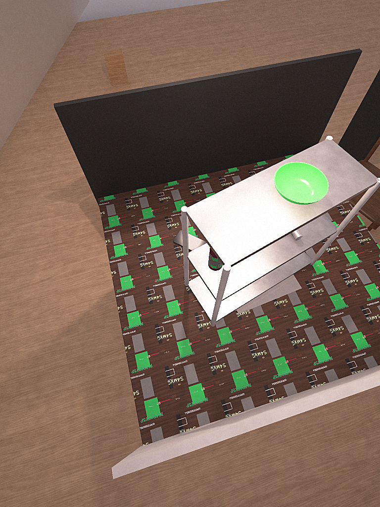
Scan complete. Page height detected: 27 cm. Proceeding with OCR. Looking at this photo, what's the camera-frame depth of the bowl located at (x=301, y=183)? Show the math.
Physical size ≈ 13.3 cm
Edges: (274, 183), (328, 183)
Size in pixels = 328 − 274 = 54 px
Focal length ≈ 290 px
Depth = focal length × physical size / size in pixels = 290 × 13.3 / 54 = 71.4 cm
